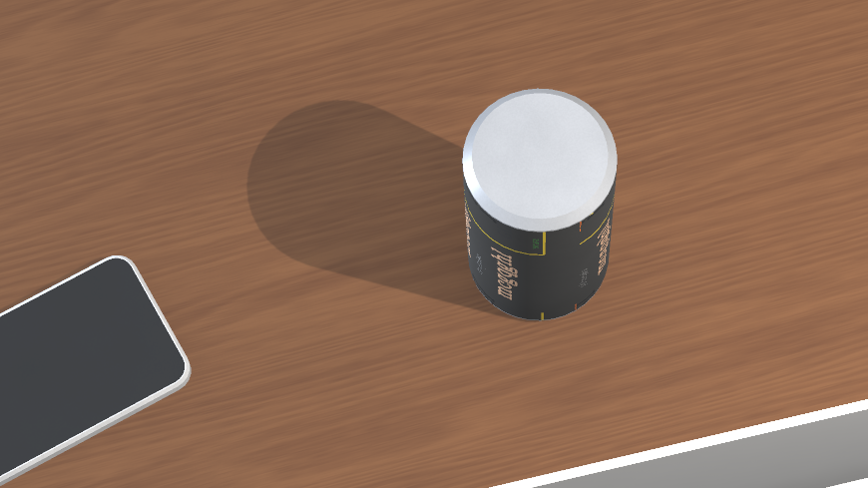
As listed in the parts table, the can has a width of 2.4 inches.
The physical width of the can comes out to 2.4 inches.
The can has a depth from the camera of 39.7 inches.
